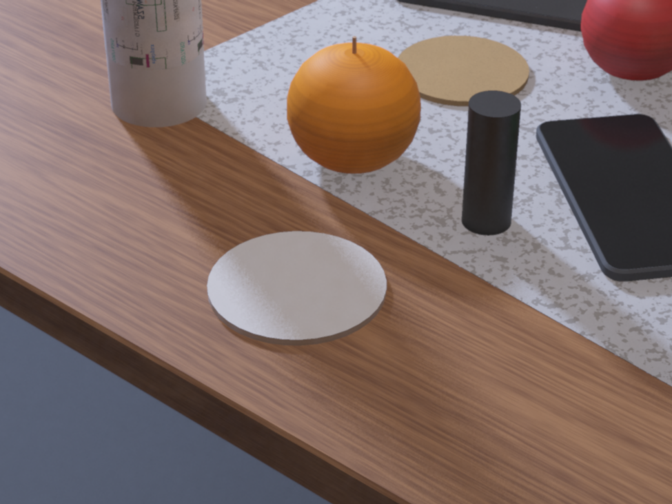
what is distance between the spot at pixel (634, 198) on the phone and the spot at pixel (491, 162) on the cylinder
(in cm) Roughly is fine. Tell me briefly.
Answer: Straight line: 10 centimetres.
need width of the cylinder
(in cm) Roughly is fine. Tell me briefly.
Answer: Something like 3 centimetres.
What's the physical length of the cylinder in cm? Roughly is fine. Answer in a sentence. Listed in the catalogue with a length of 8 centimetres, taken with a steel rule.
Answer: I'll go with the given 8 centimetres.
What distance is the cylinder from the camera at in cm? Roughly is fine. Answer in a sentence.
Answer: It's 81 centimetres away.
